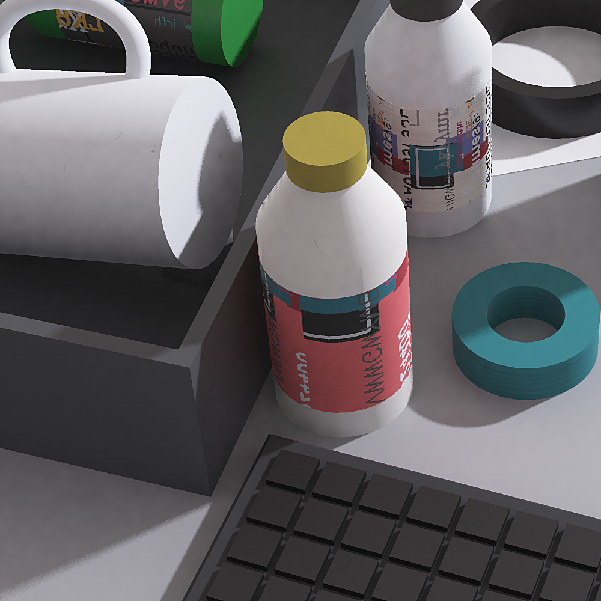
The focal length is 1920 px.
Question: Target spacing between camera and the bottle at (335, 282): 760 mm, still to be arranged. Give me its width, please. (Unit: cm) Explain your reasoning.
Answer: Distance from the camera ≈ 72.9 cm
Edges: (261, 277), (408, 270)
Span in the image = √((408 − 261)² + (277 − 270)²) = 147 px
Physical span = distance from the camera × span in the image ÷ focal length = 72.9 × 147 ÷ 1920 = 5.6 cm
